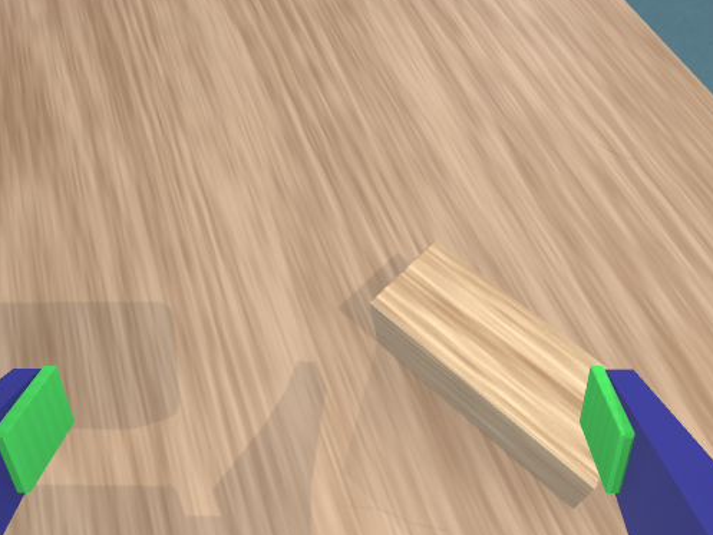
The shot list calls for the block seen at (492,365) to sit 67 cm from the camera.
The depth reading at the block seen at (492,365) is 21.6 cm.
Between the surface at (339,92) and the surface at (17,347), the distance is 19.8 cm.
